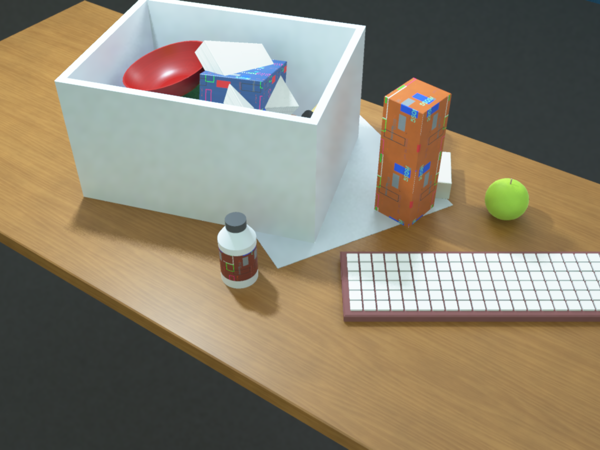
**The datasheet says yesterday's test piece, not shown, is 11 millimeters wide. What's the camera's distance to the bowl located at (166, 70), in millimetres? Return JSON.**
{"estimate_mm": 1244}

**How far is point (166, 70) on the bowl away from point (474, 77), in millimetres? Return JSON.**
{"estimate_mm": 2172}

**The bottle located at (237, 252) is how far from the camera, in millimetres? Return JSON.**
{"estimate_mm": 1025}

